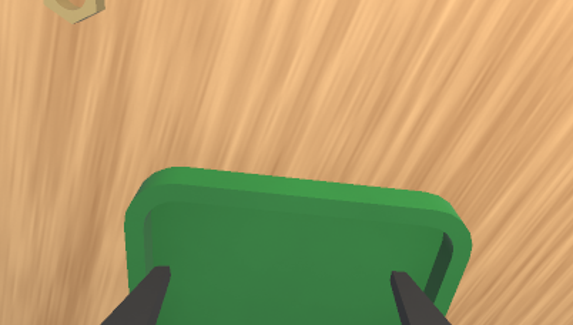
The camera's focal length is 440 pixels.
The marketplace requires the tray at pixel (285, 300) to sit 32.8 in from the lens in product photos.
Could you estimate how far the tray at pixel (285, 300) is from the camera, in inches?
7.9
